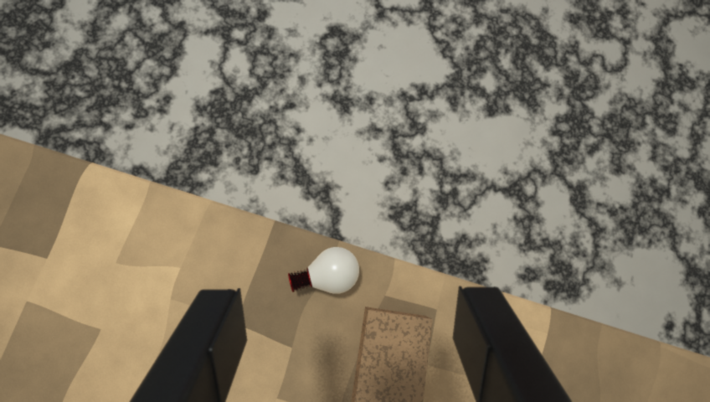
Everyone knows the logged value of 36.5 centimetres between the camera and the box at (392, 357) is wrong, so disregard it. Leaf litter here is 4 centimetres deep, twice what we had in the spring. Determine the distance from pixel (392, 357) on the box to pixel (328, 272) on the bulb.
~8.8 centimetres
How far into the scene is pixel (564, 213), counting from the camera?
~108.5 centimetres
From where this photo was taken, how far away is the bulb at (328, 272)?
~29.4 centimetres
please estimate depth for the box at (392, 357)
~30.5 centimetres
